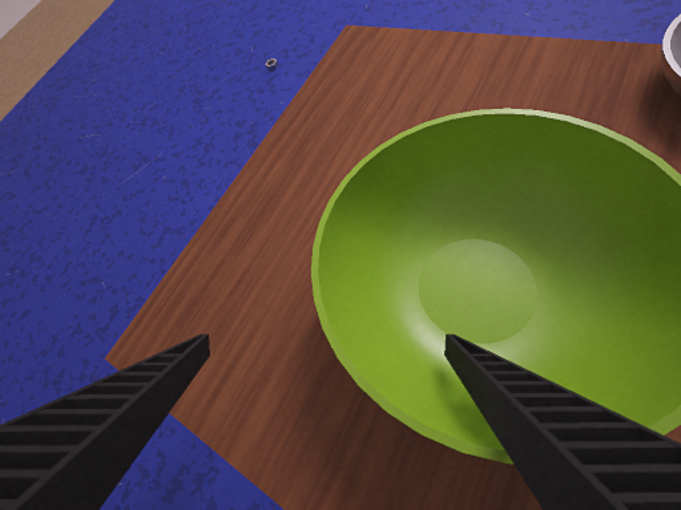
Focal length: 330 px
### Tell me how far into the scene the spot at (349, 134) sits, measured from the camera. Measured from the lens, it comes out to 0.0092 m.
About 0.233 m, going by the photo. Is 0.0092 m a typo?

